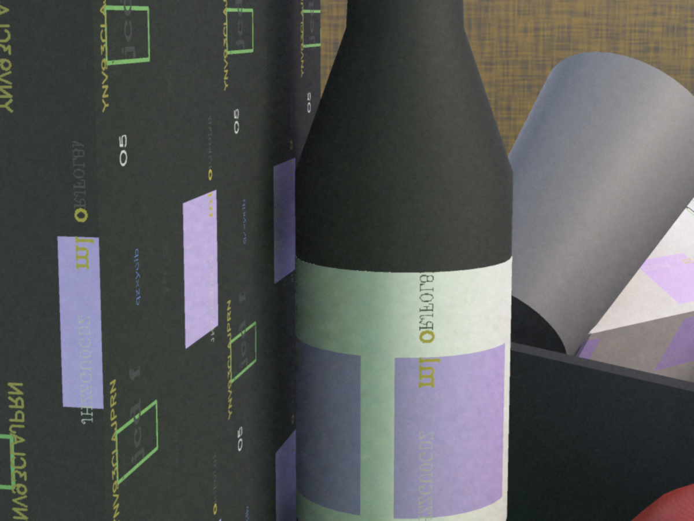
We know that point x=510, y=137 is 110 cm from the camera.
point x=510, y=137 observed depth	110 cm.
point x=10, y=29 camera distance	30.8 cm.
